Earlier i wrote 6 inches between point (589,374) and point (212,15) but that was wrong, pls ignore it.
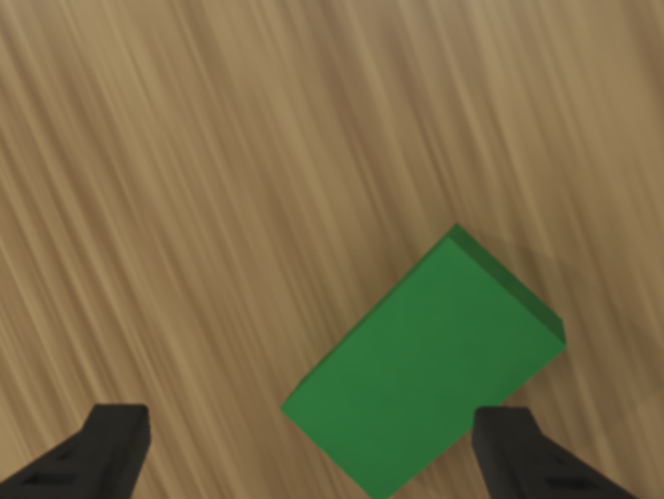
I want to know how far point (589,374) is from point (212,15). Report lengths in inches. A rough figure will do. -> 5
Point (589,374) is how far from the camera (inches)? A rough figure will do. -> 6
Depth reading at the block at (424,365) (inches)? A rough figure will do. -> 5
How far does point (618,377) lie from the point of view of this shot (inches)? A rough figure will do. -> 6
